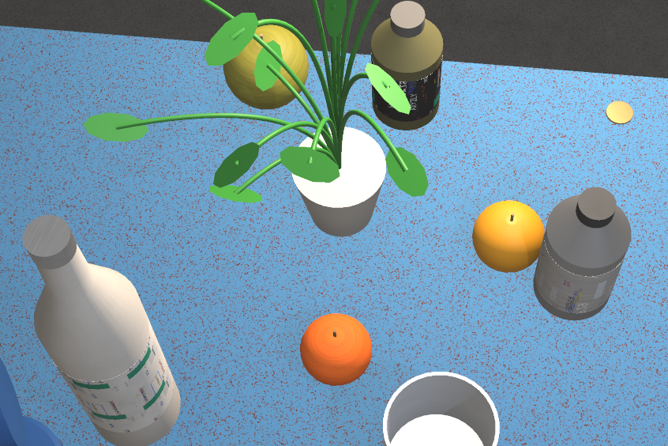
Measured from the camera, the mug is 1005 mm away.
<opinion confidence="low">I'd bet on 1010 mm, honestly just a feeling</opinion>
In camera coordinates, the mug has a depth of 1005 mm.
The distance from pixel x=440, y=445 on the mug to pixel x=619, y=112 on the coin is 378 mm.
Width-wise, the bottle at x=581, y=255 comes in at 66 mm.
